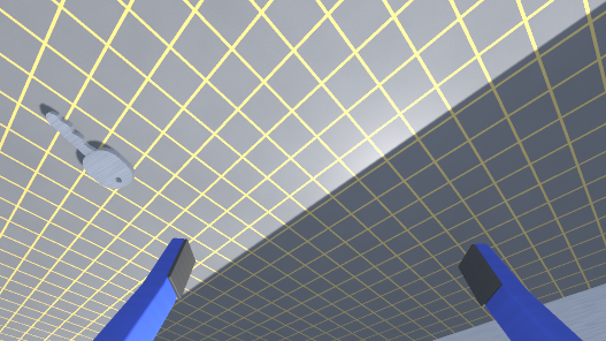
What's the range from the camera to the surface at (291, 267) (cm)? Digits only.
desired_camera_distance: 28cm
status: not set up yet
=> 21
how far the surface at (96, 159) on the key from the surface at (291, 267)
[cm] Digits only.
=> 15
